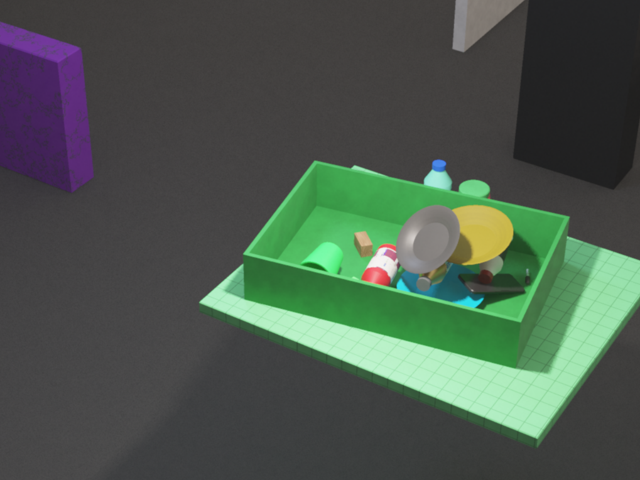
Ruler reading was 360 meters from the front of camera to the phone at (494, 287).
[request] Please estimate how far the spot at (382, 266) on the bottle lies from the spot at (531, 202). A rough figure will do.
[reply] 1.8 meters.
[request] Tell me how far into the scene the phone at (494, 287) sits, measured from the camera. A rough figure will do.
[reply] About 3.1 meters, going by the photo. Is 360 meters a typo?
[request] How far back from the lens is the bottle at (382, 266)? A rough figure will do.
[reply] 3 meters.
